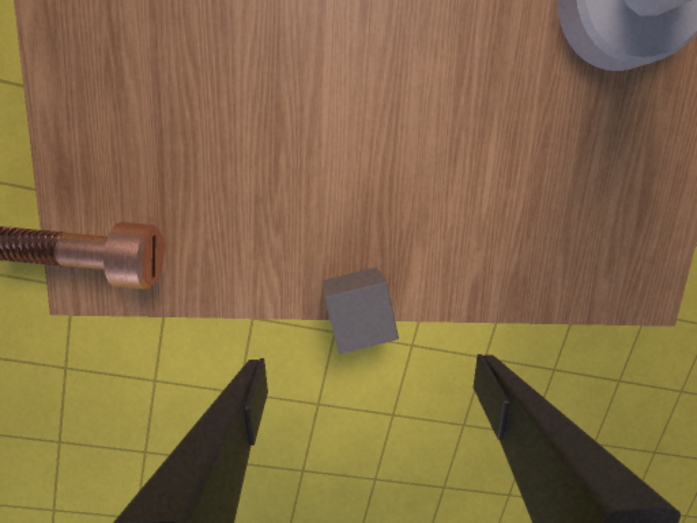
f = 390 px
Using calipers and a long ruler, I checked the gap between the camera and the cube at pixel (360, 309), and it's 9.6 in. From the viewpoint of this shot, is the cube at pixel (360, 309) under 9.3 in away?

No

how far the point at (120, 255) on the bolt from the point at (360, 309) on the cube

About 5.6 in

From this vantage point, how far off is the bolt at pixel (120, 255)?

About 8.8 in

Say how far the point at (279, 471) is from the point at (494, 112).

About 12.3 in

